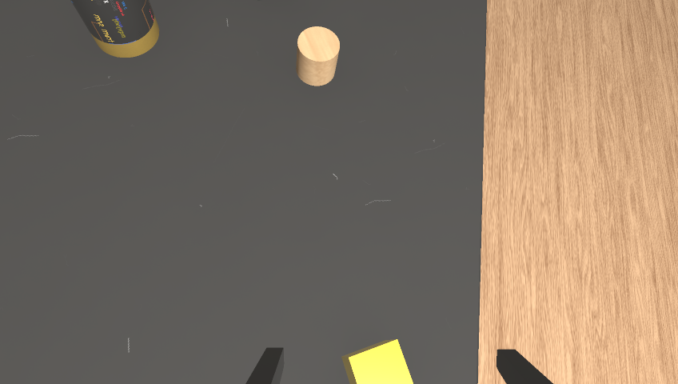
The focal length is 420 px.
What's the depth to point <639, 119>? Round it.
127 centimeters
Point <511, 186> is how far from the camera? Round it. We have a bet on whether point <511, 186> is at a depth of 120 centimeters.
113 centimeters
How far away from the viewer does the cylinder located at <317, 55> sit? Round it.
31 centimeters
